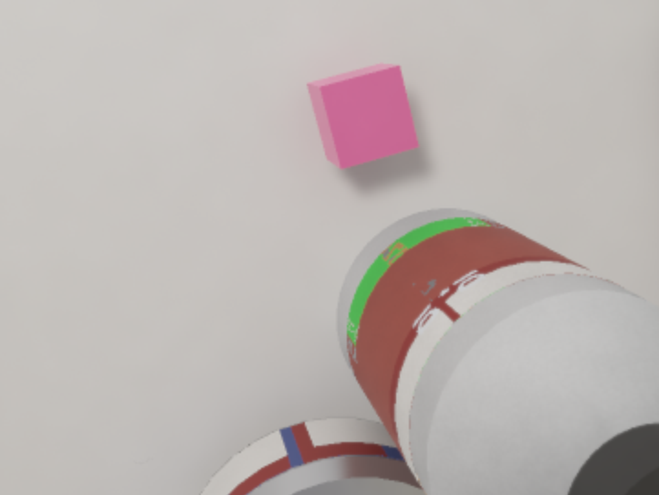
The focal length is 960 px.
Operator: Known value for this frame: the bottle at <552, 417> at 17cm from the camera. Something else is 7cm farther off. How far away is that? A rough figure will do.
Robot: It works out to 24cm.
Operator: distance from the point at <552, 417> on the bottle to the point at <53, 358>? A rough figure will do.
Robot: It comes to 15cm.
